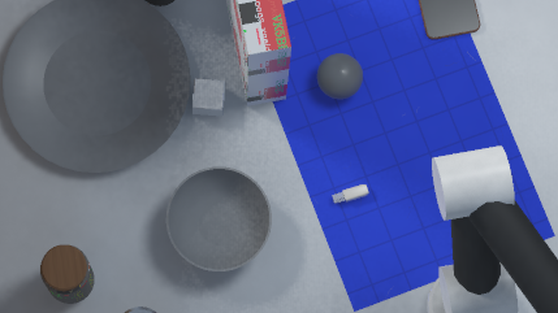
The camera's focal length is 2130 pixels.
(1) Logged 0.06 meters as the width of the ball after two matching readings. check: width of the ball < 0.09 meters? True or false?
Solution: True
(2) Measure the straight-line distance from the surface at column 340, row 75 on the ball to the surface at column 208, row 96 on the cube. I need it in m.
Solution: 0.18 meters
